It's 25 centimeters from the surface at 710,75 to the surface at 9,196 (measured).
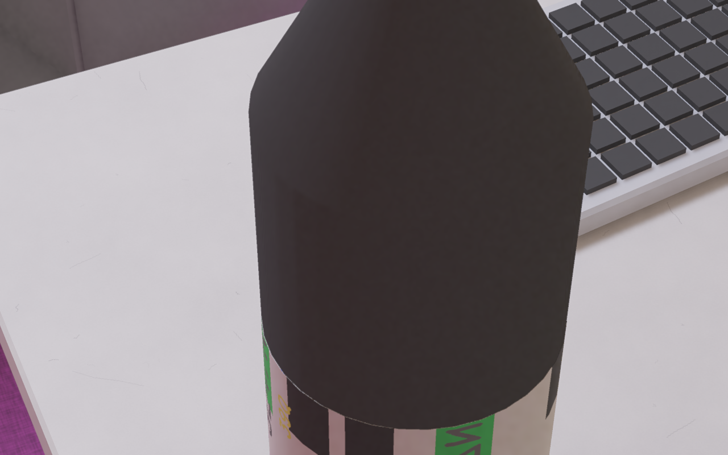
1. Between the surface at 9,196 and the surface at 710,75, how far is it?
25 centimeters
